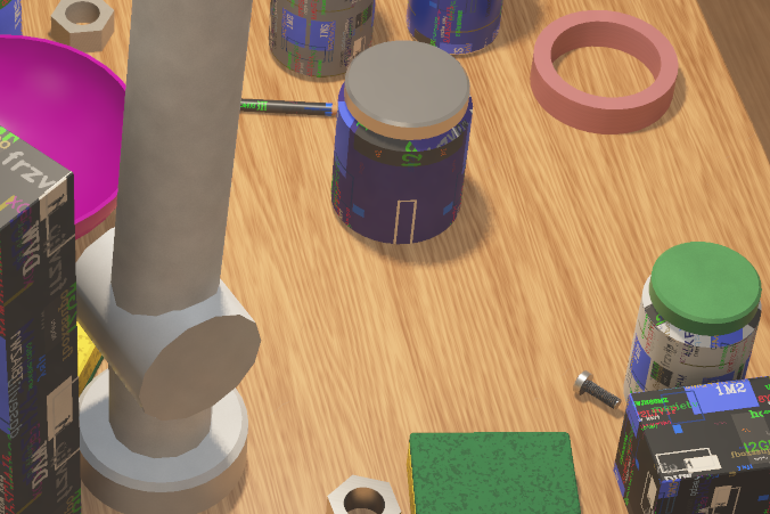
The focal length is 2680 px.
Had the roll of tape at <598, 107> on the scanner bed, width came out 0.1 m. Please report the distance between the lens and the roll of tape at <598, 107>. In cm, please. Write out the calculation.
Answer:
Actual size = 10.0 cm (given)
Endpoints: (532, 62), (675, 82)
Size in pixels = √((675 − 532)² + (82 − 62)²) = 144 px
Distance from the camera = focal length × actual size / size in pixels = 2680 × 10.0 / 144 = 186.1 cm
